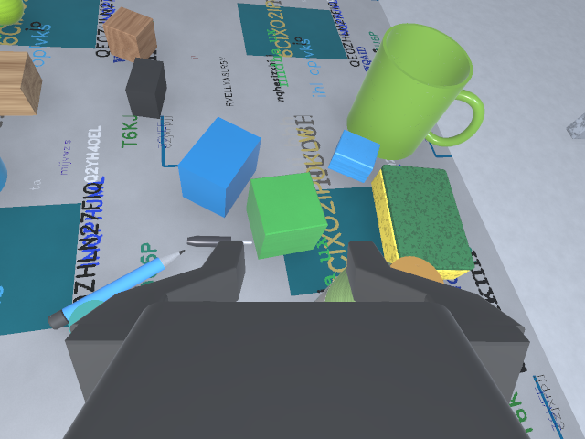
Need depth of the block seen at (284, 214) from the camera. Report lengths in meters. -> 0.269 m
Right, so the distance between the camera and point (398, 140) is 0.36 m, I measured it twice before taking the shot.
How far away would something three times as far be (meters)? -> 1.08 m
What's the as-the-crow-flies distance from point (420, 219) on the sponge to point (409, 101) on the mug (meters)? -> 0.107 m
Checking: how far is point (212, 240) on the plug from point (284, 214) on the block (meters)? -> 0.069 m
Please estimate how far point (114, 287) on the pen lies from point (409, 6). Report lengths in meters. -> 2.693 m
